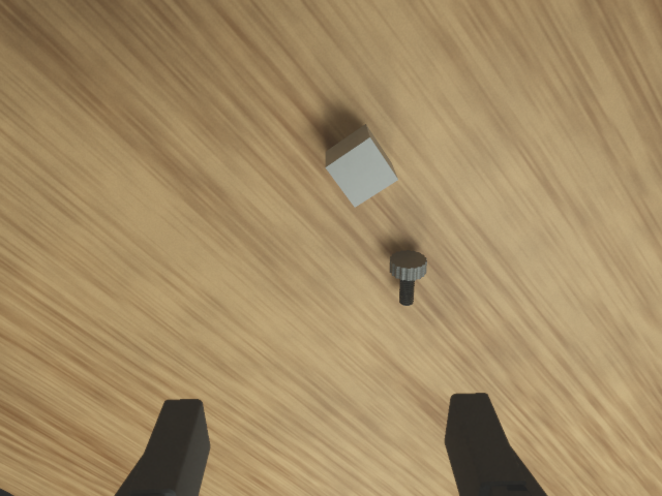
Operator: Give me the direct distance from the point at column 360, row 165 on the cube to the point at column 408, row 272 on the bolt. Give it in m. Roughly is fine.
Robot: Roughly 0.06m
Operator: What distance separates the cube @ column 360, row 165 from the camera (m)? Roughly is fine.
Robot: Roughly 0.2m
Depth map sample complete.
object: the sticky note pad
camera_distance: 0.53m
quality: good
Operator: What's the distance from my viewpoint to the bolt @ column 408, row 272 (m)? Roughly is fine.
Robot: Roughly 0.23m
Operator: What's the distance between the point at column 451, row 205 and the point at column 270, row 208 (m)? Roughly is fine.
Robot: Roughly 0.09m
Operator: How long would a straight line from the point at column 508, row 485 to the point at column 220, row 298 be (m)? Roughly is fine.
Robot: Roughly 0.19m
